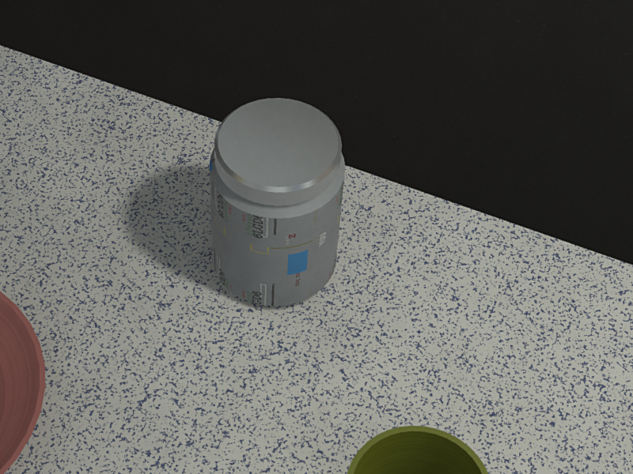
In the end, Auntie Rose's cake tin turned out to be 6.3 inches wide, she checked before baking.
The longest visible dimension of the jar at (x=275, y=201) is 5 inches.
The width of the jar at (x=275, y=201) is 3 inches.
